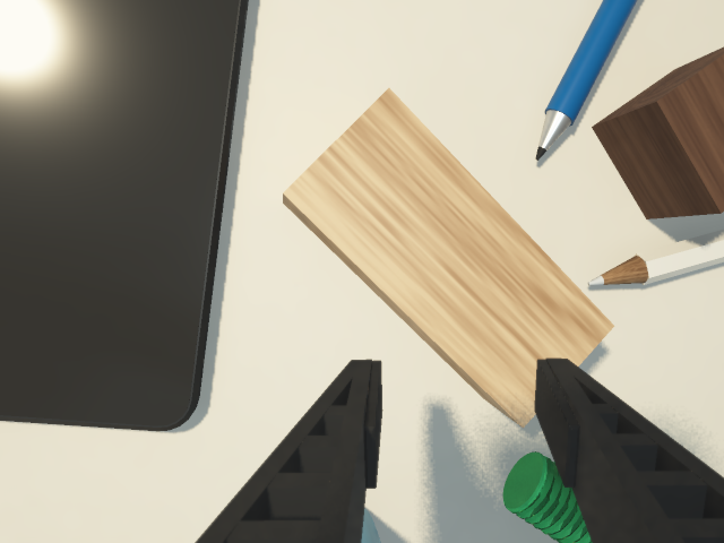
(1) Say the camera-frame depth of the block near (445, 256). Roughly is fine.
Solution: Estimated at 16 cm.
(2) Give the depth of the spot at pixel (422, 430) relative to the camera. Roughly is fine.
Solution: About 20 cm.
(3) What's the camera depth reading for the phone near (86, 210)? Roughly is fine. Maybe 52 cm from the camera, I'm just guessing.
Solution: Roughly 18 cm from the viewpoint.
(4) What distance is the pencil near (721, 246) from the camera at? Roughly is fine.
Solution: Its depth is about 20 cm.
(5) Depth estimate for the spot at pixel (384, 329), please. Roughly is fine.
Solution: 20 cm or so.
